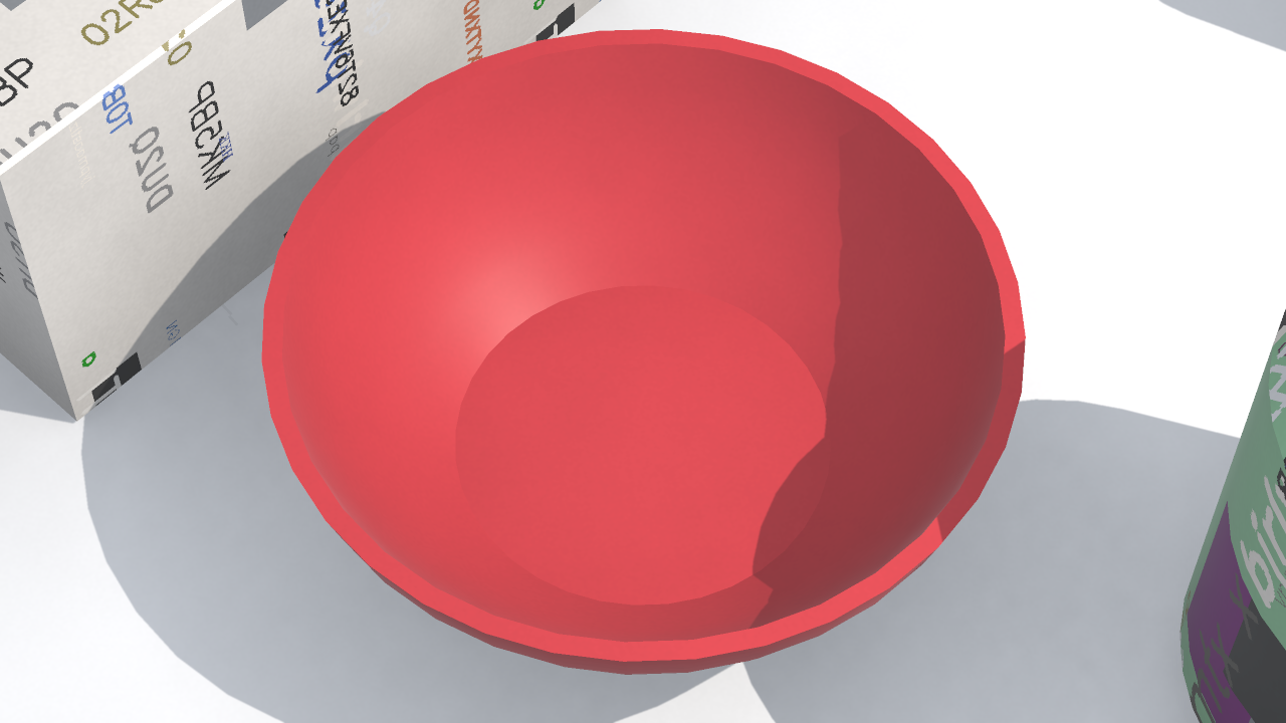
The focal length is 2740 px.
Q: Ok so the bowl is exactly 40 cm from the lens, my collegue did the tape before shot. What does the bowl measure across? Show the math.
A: Distance = 40.0 cm (your figure)
Edge pixels: (270, 413), (1018, 289)
Size in pixels = √((1018 - 270)² + (413 - 289)²) = 758 px
Actual size = distance · size in pixels / focal length = 40.0 · 758 / 2740 = 11.1 cm
